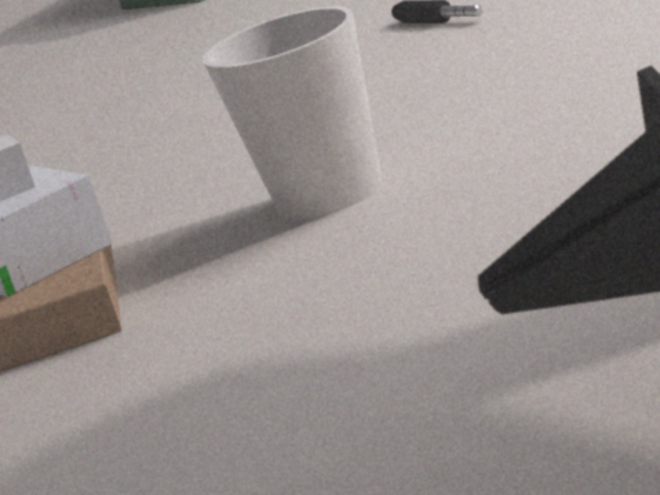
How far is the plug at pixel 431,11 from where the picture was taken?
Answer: 179.7 centimeters
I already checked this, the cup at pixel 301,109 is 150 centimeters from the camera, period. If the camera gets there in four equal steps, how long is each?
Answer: 37.5 centimeters
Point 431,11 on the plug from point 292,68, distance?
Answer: 29.7 centimeters
